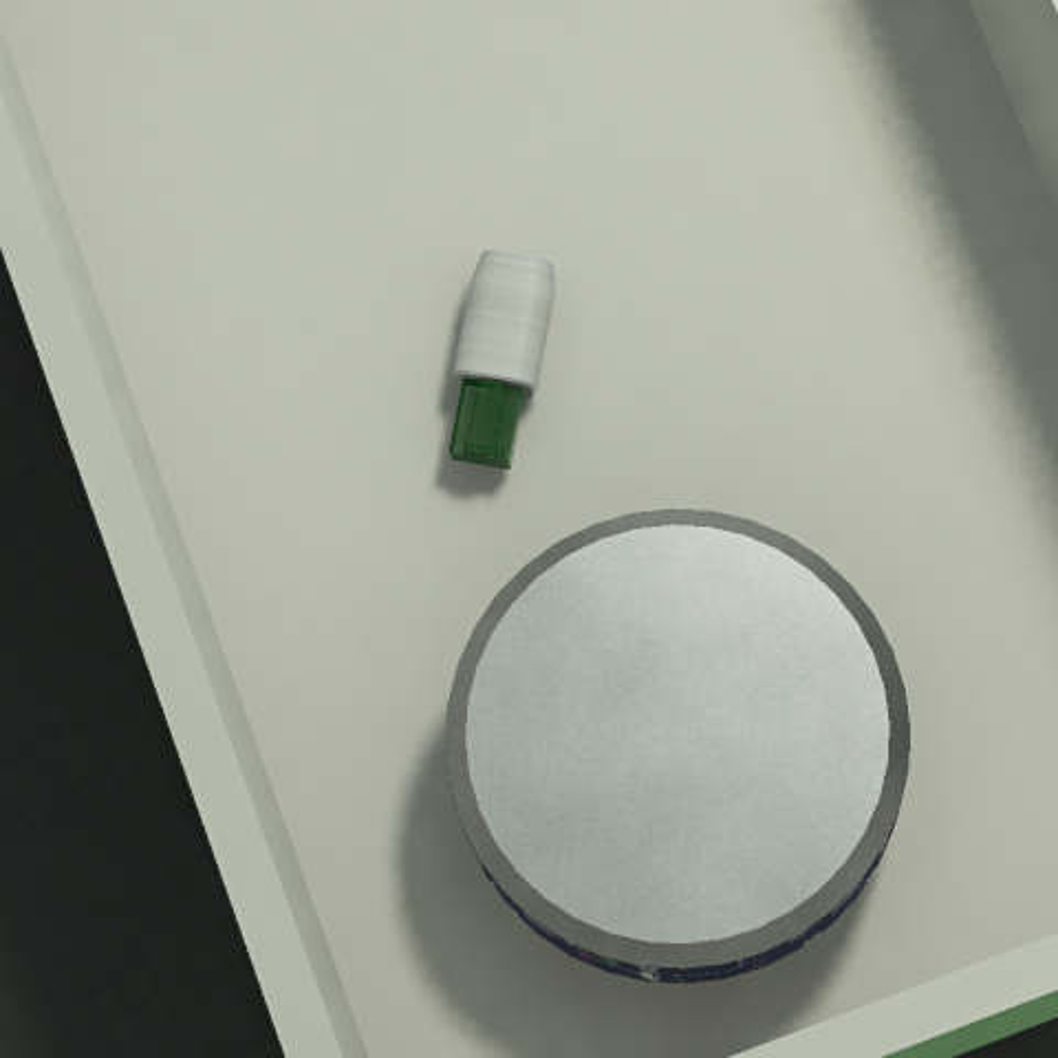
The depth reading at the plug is 74 cm.
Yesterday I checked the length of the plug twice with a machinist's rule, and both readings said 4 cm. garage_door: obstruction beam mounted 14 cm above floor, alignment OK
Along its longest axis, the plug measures 4 cm.
